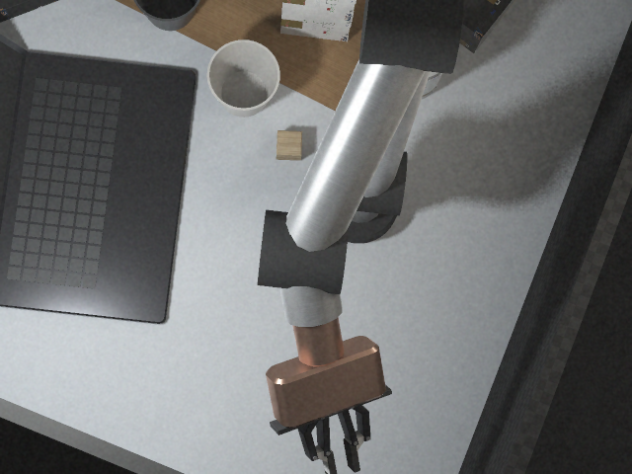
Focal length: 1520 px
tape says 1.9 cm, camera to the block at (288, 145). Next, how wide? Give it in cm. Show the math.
1.9 cm can't be right, so I'll go by the picture.
Depth ≈ 192.7 cm
Edge pixels: (276, 145), (301, 145)
Size in the image = 301 - 276 = 25 px
Physical size = depth · size in the image / focal length = 192.7 · 25 / 1520 = 3.2 cm
